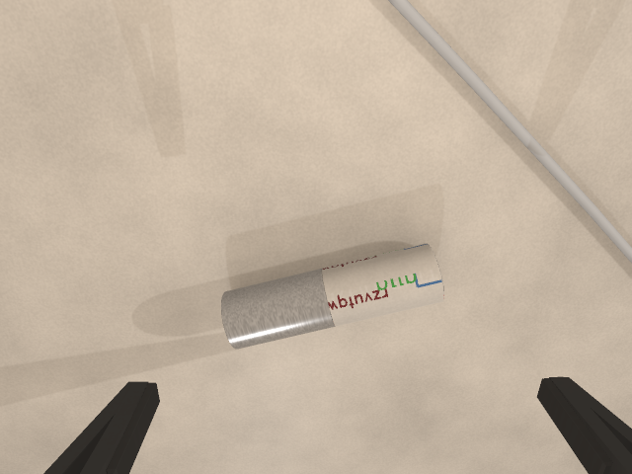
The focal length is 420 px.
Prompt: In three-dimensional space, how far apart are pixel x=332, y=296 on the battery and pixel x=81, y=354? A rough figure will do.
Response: 4 inches

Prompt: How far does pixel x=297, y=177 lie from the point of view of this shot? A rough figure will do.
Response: 5 inches

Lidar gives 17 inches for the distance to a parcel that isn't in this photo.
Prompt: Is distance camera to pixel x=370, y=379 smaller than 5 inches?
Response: No

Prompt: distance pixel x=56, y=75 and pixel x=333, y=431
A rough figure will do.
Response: 6 inches

